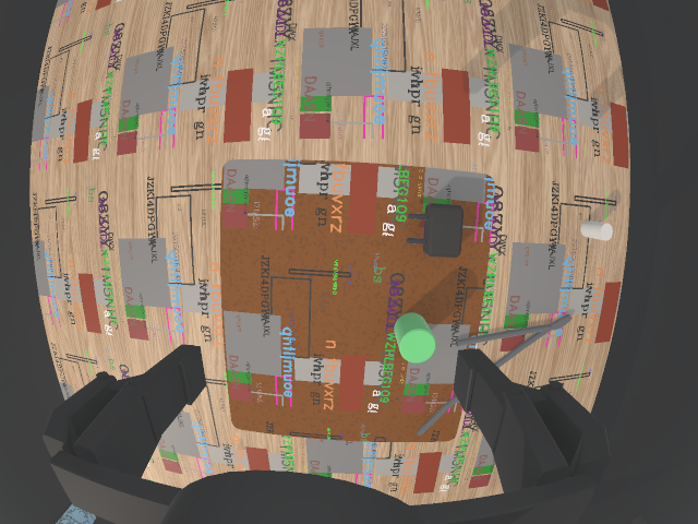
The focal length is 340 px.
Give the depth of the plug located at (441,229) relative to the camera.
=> It's roughly 24.8cm from the lens.
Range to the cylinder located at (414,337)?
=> Somewhere near 24.6cm.
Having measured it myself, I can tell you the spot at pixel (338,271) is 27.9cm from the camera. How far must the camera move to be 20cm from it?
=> It works out to 7.9cm.
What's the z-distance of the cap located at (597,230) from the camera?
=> It's 24.3cm away.
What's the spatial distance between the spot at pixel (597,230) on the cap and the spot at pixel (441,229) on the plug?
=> 14.7cm
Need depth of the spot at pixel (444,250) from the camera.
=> The camera is 25cm from the spot at pixel (444,250).
